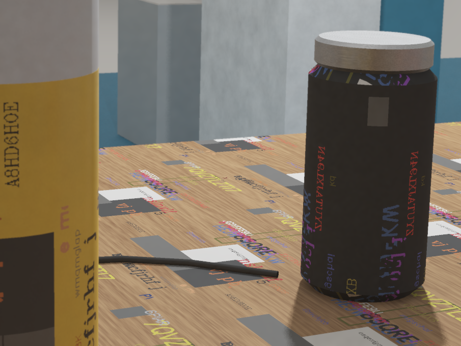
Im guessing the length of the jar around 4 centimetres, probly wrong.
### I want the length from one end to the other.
Approx. 15 centimetres.

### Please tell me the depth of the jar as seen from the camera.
Approx. 62 centimetres.

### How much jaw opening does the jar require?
Approx. 7 centimetres.

